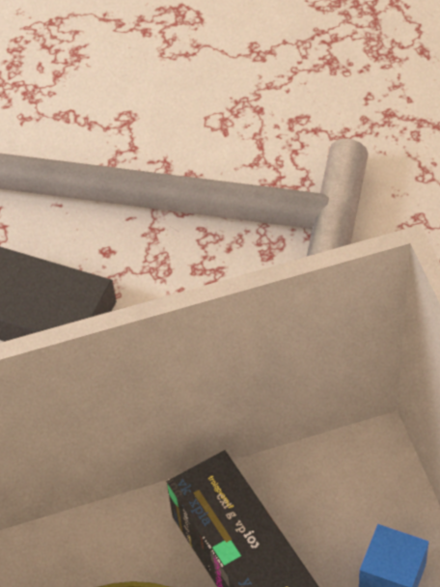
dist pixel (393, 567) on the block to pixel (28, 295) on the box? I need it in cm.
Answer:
29.4 cm
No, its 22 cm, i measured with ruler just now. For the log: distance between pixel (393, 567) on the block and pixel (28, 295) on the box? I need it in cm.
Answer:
22 cm
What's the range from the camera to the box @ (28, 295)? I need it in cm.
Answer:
72.2 cm
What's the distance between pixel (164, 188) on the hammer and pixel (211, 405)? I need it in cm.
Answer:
15.5 cm
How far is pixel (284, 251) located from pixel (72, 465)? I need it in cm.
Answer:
17.1 cm
